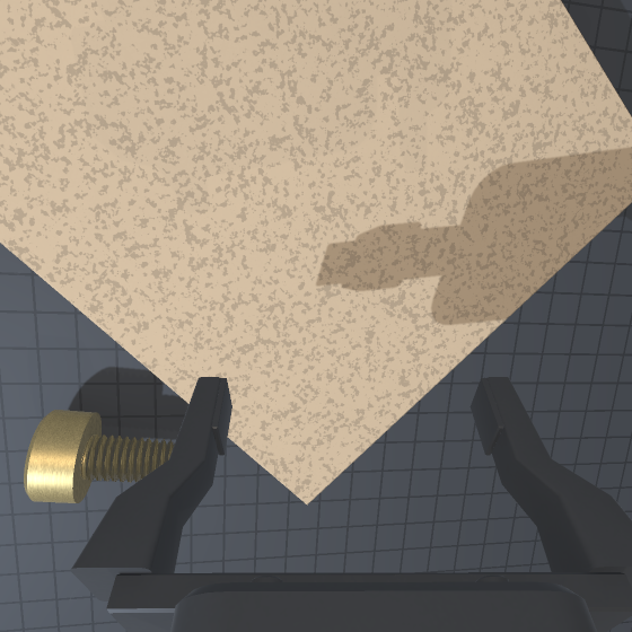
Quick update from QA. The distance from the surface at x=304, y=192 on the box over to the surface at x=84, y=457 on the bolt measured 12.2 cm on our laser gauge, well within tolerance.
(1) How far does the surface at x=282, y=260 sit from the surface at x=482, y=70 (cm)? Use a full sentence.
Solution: Going straight from the surface at x=482, y=70 to the surface at x=282, y=260 covers 7.9 cm.
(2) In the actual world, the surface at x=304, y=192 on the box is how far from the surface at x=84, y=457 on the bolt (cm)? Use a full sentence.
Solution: The Euclidean distance from the surface at x=304, y=192 on the box to the surface at x=84, y=457 on the bolt measures 12.2 cm.
